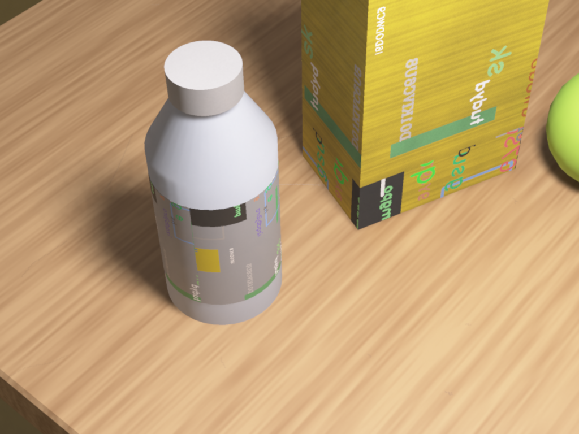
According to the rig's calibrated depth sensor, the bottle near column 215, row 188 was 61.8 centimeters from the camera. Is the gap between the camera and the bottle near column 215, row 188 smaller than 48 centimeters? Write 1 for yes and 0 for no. 0
